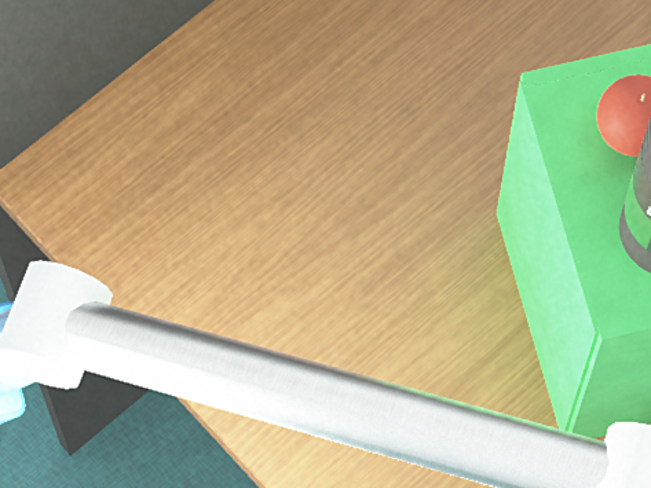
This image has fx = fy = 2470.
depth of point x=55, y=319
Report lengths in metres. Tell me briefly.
Roughly 1.91 metres.

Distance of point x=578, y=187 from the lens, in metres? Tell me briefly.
I'd estimate 2.06 metres.

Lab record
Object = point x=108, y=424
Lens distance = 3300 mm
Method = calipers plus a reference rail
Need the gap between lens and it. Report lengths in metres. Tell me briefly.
3.3 metres.

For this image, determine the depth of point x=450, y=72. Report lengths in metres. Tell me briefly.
That's 2.45 metres.

